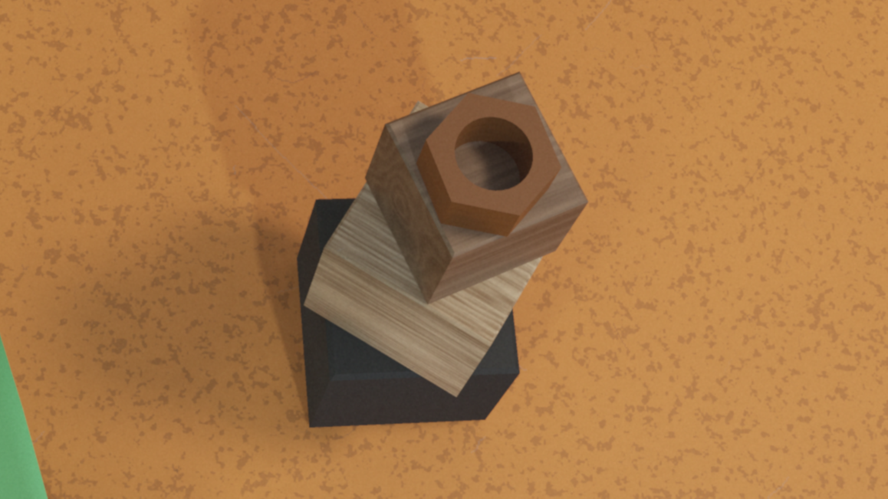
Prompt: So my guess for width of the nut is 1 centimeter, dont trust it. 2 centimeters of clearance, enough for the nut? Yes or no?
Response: No

